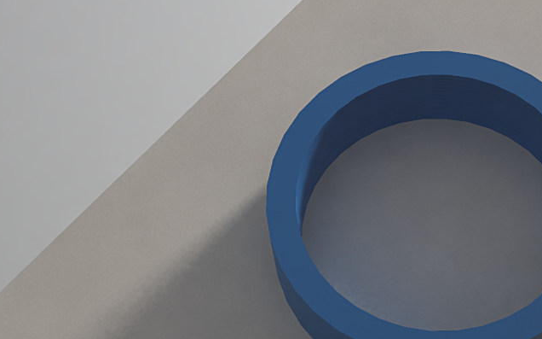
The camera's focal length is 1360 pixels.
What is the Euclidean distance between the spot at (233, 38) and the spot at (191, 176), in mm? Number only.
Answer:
1294
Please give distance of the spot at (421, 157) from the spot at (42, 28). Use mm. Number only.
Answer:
1369
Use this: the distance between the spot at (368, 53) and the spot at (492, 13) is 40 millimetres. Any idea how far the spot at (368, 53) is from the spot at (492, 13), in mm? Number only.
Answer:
40
